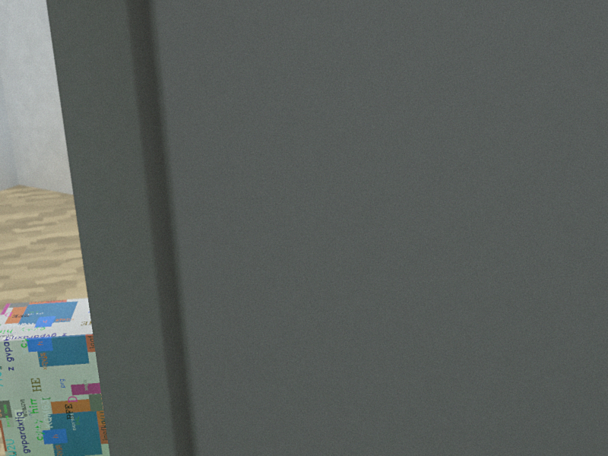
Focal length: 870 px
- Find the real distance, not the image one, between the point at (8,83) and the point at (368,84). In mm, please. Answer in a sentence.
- The point at (8,83) and the point at (368,84) are 4730 millimeters apart.
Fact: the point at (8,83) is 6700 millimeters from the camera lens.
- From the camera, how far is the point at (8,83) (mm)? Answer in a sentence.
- Relative to the camera, the point at (8,83) sits at a depth of 6700 millimeters.
